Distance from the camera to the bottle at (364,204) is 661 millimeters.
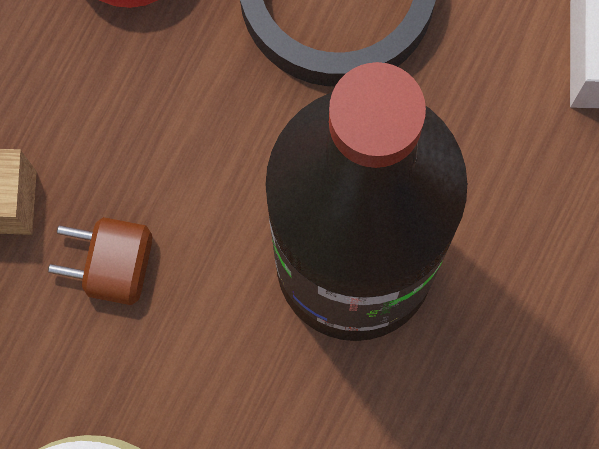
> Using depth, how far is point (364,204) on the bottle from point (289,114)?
278 millimeters
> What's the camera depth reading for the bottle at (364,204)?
661 millimeters
